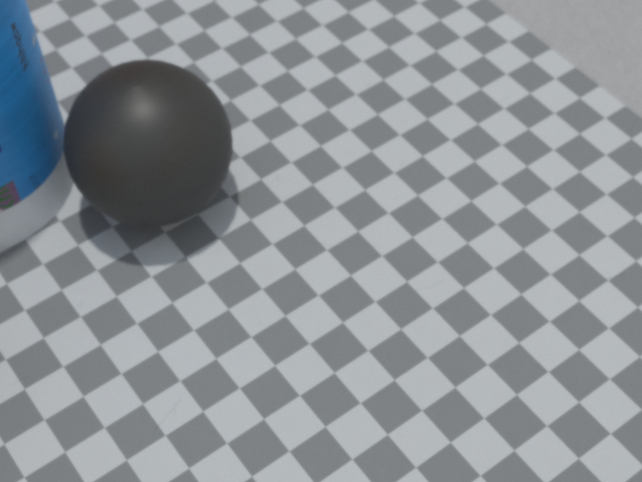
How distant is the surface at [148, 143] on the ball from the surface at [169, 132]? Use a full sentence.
A straight line from the surface at [148, 143] on the ball to the surface at [169, 132] would be 6 millimetres long.
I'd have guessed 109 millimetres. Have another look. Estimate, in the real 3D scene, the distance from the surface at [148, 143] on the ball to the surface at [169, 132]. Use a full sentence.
Going straight from the surface at [148, 143] on the ball to the surface at [169, 132] covers 6 millimetres.
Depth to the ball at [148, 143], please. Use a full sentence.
The ball at [148, 143] has a depth from the camera of 274 millimetres.
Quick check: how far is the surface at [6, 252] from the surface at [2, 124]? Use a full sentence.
From the surface at [6, 252] to the surface at [2, 124] it is 46 millimetres.
